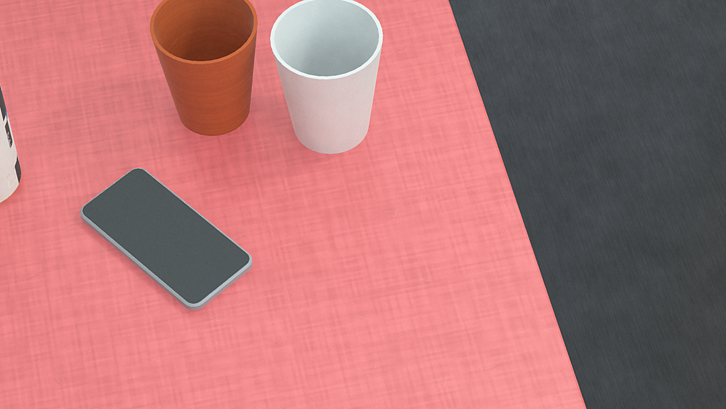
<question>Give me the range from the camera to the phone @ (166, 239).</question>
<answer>Maybe 1.67 metres.</answer>
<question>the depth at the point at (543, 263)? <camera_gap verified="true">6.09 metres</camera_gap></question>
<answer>The camera is 6.09 metres from the point at (543, 263).</answer>
